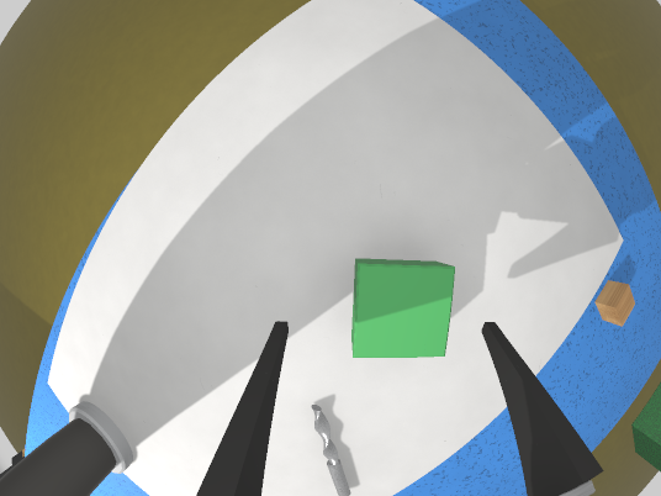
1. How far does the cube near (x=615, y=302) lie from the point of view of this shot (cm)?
Depth: 14 centimeters.
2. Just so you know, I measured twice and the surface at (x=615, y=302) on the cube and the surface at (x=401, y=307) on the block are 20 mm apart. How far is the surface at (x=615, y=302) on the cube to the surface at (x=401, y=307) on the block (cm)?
20 mm can't be right. It looks like about 19.8 centimeters.
